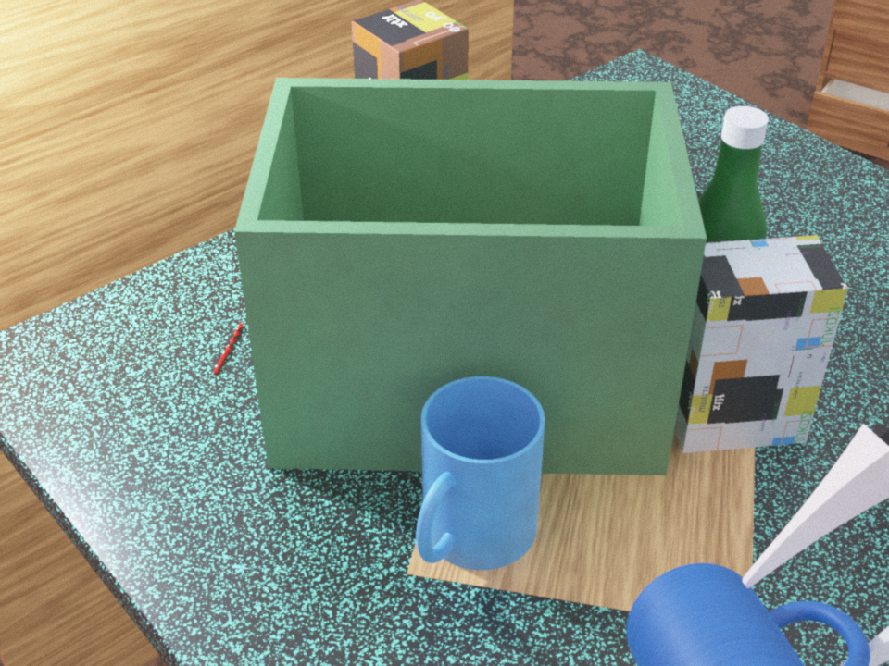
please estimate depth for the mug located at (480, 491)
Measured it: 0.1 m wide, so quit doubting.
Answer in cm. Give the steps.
Real size = 10.0 cm (from the question)
Edge pixels: (422, 470), (540, 476)
Apparent size = √((540 - 422)² + (476 - 470)²) = 118 px
Focal length ≈ 1220 px
Distance = focal length · real size / apparent size = 1220 · 10.0 / 118 = 103.4 cm
